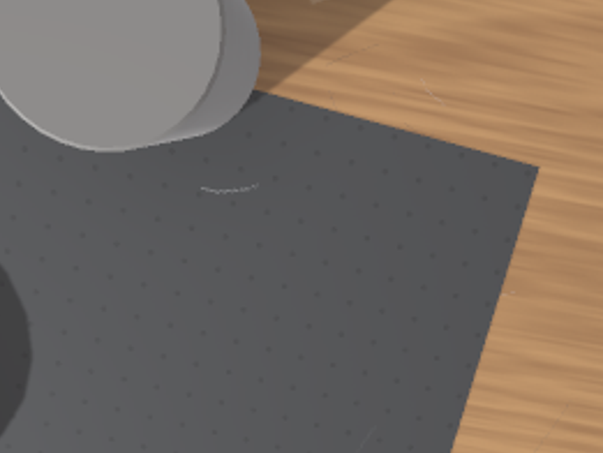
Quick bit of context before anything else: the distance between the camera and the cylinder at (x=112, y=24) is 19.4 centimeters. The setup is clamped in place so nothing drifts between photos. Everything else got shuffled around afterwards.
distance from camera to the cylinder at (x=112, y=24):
19.4 centimeters
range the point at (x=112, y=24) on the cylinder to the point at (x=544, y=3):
14.6 centimeters
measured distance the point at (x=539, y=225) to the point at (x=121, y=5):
15.7 centimeters
